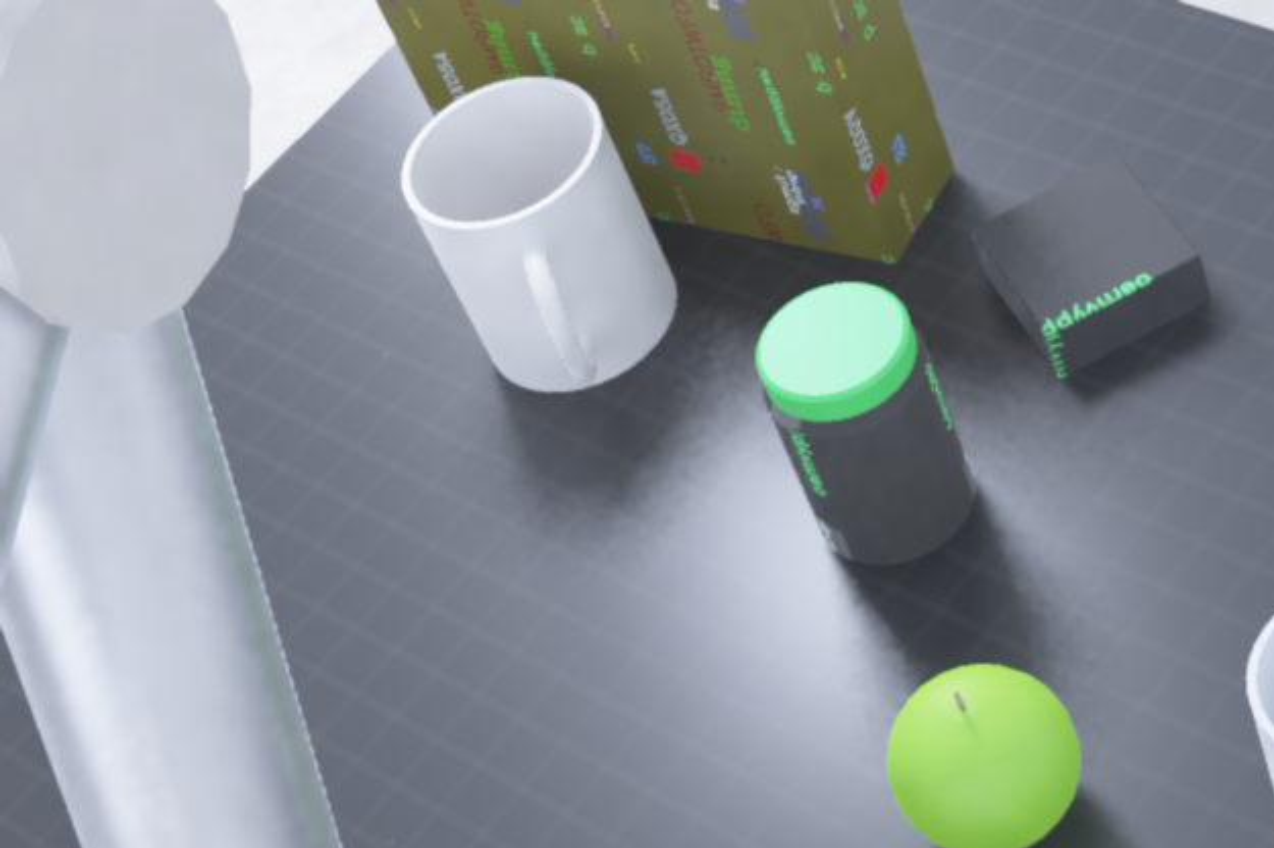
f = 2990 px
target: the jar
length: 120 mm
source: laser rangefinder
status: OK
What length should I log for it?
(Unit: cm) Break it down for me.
Actual size = 12.0 cm, as given
Answer: 12.0 cm
